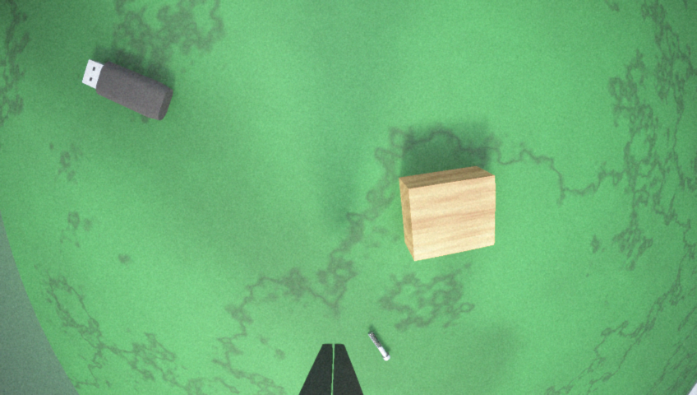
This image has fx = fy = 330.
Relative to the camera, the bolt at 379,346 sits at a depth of 171 mm.
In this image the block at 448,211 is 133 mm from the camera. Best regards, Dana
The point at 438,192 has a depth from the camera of 130 mm.
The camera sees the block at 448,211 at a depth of 133 mm.
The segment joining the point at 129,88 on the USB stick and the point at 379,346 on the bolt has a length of 183 mm.
